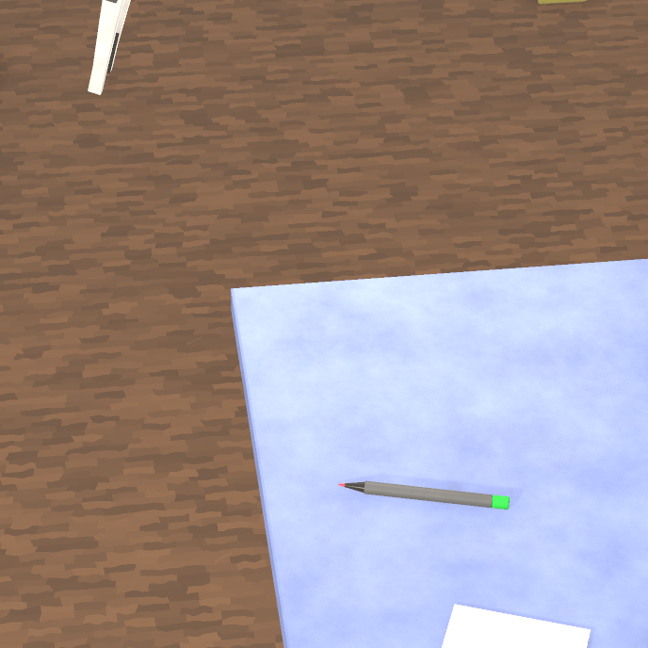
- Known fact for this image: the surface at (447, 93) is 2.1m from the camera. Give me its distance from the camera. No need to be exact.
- 2.1m
